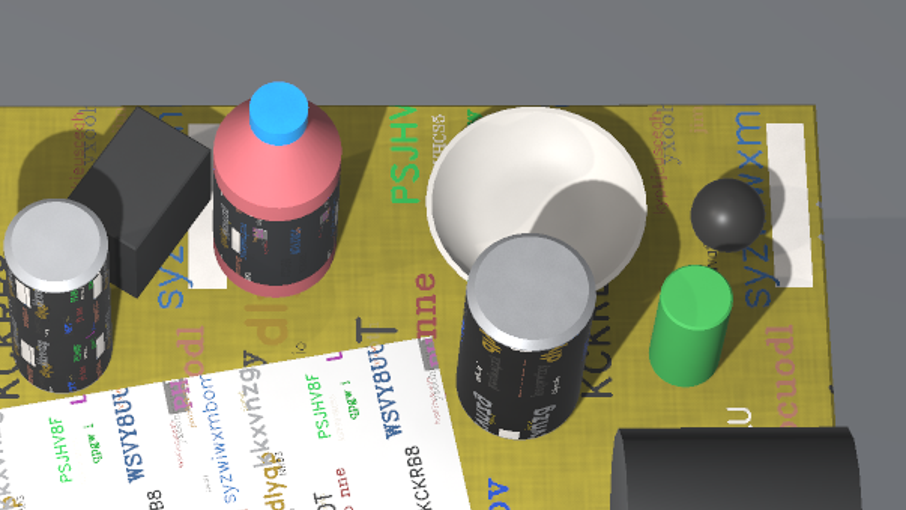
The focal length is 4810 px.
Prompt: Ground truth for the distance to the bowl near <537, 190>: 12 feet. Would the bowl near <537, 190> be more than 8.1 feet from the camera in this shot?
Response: yep

